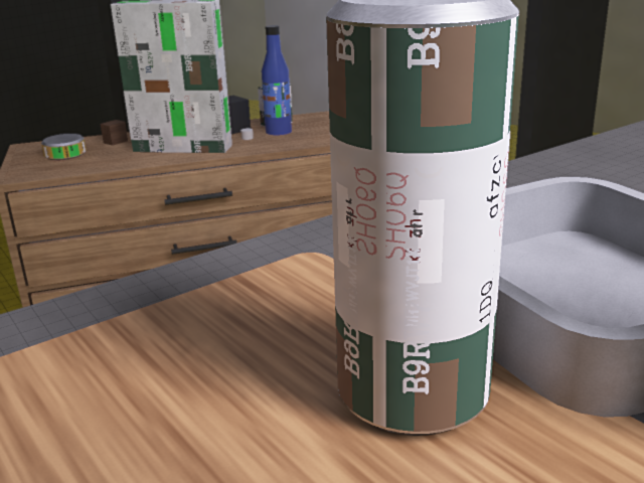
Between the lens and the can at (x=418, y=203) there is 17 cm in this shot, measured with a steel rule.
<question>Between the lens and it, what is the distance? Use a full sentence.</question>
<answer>The range from the camera to the can at (x=418, y=203) is 17 cm.</answer>
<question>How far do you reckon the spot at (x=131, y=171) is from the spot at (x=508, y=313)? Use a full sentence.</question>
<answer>The vector from the spot at (x=131, y=171) to the spot at (x=508, y=313) has a length of 108.2 cm.</answer>
